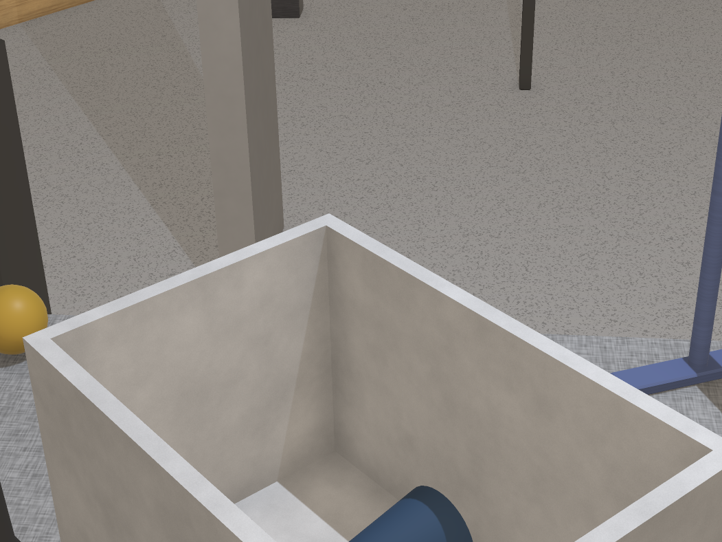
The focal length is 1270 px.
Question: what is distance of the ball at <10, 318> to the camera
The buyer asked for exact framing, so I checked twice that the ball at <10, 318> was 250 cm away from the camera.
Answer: It's 250 cm, as stated.

